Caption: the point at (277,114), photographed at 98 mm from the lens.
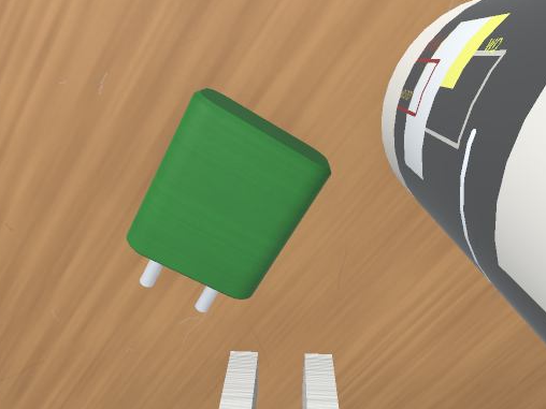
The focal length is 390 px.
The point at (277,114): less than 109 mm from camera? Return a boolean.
true
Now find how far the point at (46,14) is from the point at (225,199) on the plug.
58 mm
